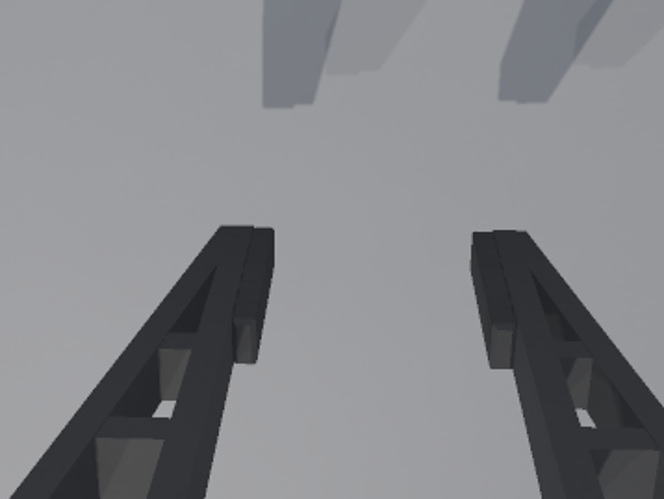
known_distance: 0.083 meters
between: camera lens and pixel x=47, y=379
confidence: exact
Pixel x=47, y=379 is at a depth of 0.083 meters.
